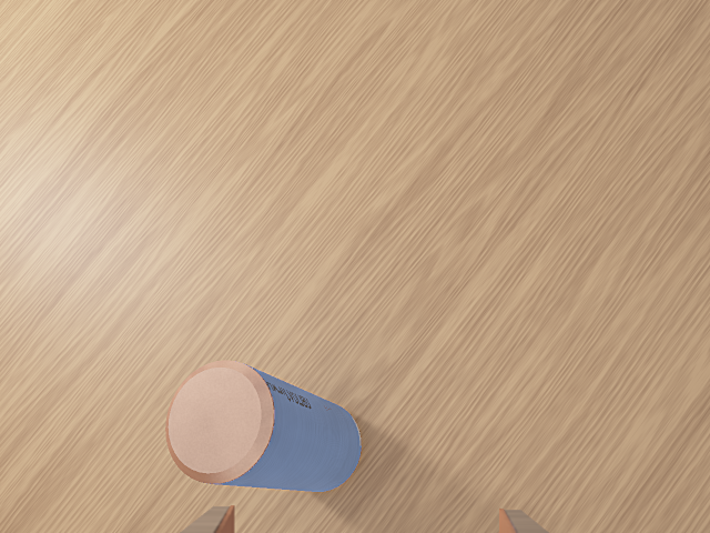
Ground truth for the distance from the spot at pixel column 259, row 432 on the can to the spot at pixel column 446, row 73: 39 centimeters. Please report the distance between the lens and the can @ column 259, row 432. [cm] The depth of the can @ column 259, row 432 is 36 centimeters.
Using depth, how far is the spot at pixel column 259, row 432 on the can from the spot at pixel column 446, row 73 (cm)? The direct distance between the spot at pixel column 259, row 432 on the can and the spot at pixel column 446, row 73 works out to 39 centimeters.
